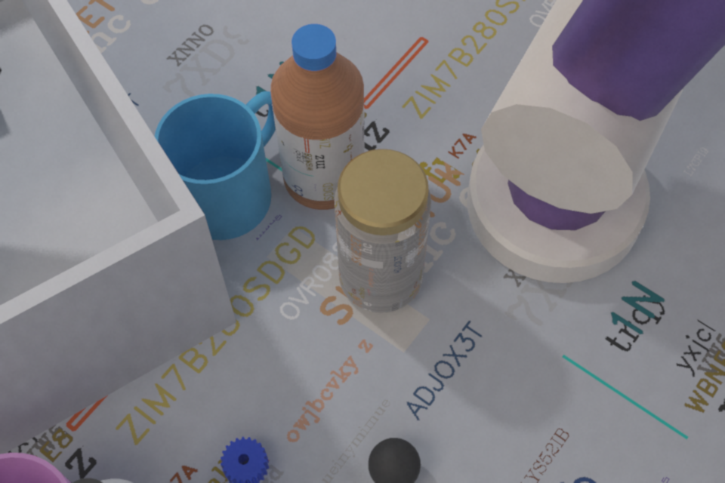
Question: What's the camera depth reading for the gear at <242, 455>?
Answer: Approximately 714 mm.

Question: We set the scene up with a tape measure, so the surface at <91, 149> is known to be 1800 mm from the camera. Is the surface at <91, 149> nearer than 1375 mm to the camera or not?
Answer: No.

